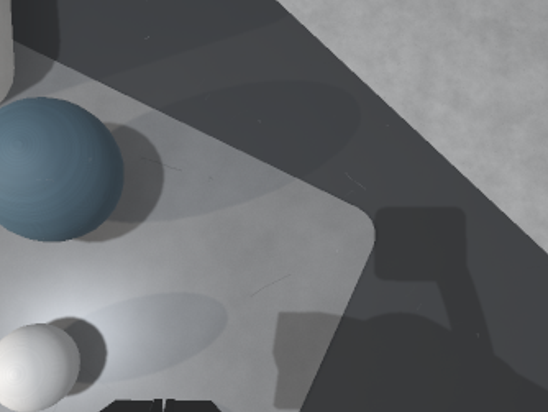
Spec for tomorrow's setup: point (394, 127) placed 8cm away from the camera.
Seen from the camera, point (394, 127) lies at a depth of 25cm.
